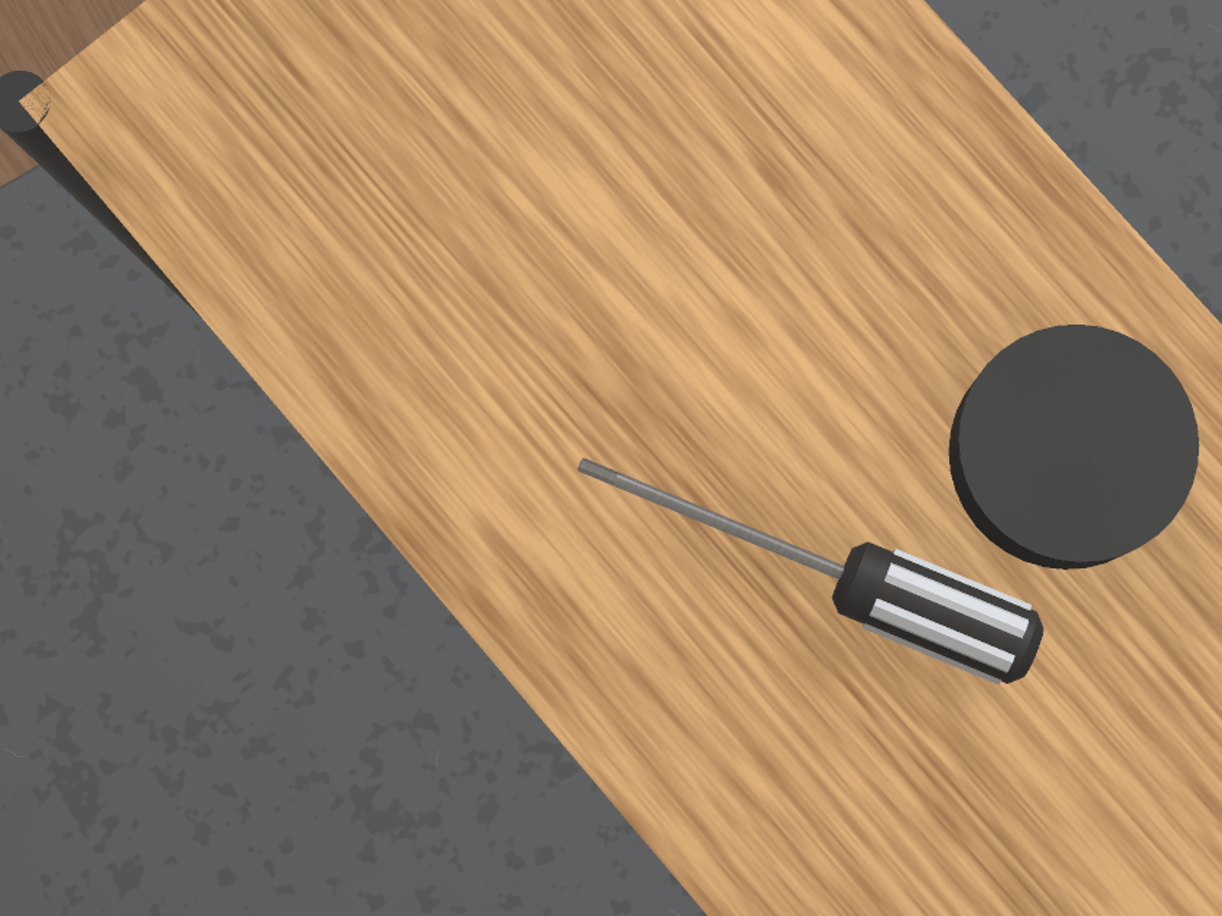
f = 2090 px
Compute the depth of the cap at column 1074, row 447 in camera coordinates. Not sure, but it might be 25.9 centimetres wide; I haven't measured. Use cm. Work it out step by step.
Physical size ≈ 6.2 cm
Edge pixels: (986, 535), (1160, 361)
Size in pixels = √((1160 − 986)² + (535 − 361)²) = 246 px
Depth = focal length × physical size ÷ size in pixels = 2090 × 6.2 ÷ 246 = 52.7 cm
